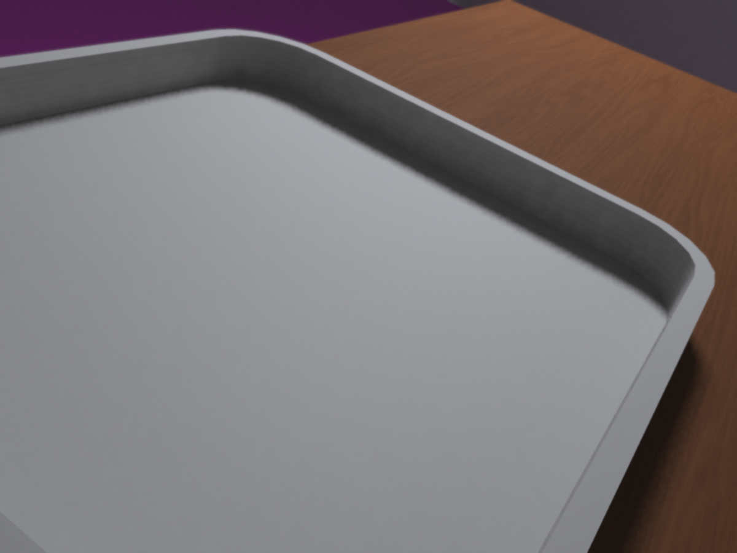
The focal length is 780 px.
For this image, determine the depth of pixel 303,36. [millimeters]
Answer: approximately 3451 millimetres
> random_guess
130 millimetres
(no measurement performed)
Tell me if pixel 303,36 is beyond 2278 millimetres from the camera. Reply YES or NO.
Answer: YES
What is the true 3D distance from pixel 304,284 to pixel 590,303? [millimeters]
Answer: approximately 107 millimetres
